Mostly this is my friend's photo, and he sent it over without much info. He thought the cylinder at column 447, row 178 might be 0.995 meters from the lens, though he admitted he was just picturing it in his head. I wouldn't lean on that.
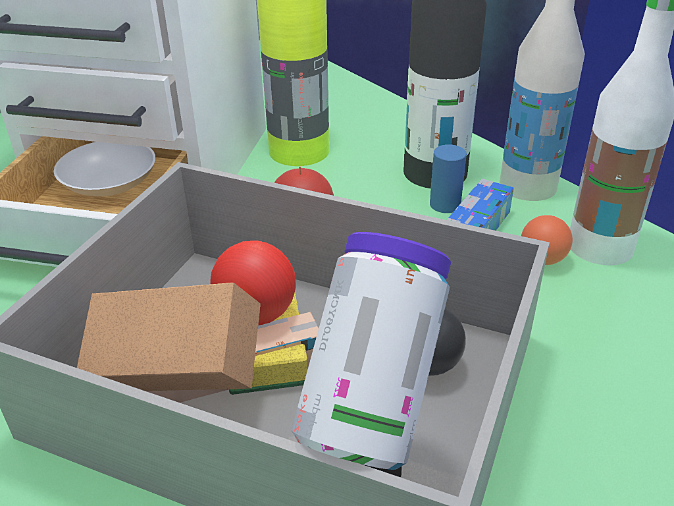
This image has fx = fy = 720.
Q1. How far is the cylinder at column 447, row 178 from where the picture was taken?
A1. 0.883 meters.

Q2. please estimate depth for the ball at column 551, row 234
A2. 0.791 meters.

